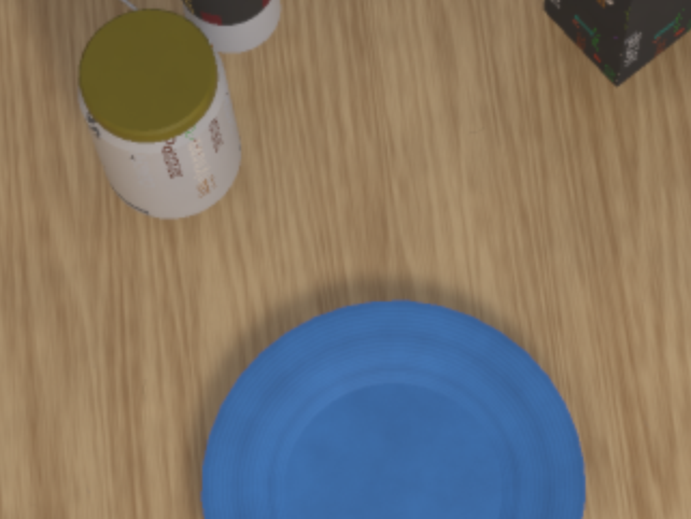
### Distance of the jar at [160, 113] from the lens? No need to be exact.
128 centimeters

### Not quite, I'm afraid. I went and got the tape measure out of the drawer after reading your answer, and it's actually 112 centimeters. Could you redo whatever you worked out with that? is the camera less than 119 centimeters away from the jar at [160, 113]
Yes

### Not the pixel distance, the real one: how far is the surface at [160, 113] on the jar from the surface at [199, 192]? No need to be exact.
9 centimeters

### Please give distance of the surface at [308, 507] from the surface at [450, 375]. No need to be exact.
10 centimeters

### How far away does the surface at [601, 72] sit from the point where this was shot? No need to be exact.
124 centimeters

